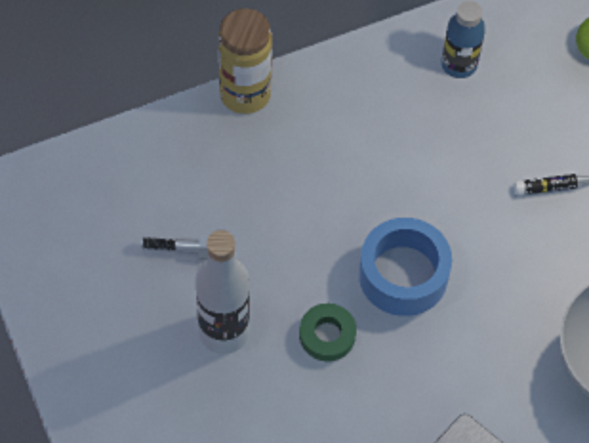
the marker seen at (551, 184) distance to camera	2.13 metres
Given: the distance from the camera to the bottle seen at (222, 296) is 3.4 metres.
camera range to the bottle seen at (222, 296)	3.4 metres
